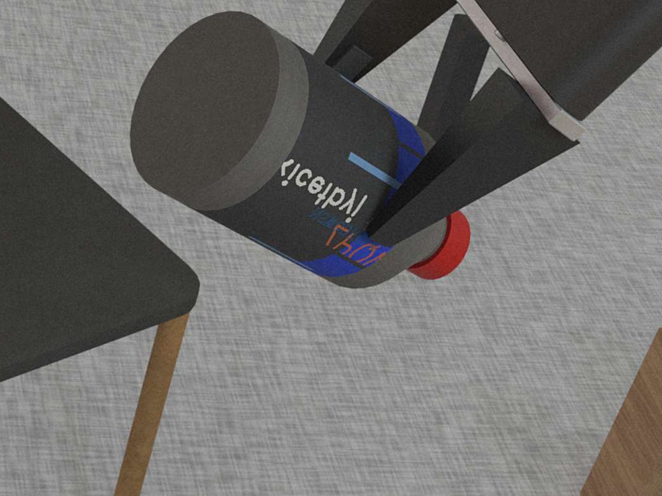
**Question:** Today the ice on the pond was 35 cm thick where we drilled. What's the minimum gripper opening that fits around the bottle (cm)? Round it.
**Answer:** roughly 6 cm

